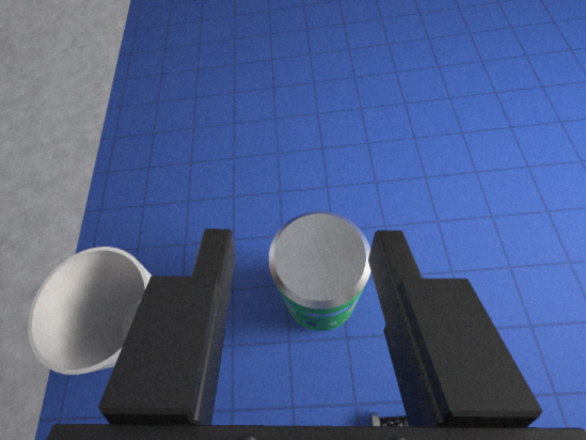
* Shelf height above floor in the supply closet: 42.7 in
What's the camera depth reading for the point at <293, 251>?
Approx. 8.5 in
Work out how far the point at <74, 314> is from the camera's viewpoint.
Approx. 10.6 in
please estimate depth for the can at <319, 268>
Approx. 8.3 in
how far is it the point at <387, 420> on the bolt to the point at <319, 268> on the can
Approx. 6 in
